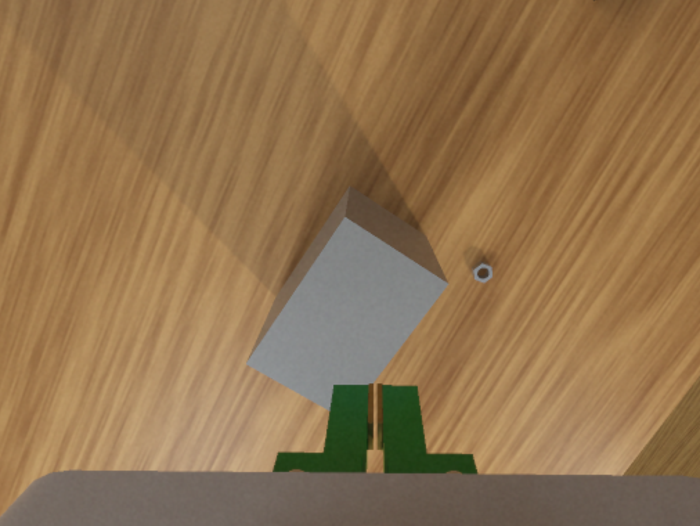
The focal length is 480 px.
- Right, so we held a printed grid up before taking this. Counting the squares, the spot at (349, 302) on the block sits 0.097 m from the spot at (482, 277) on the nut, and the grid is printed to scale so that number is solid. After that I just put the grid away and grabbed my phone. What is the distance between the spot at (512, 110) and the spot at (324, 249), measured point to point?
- It comes to 0.123 m.
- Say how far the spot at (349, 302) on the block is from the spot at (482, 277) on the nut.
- The stated value is 0.097 m.
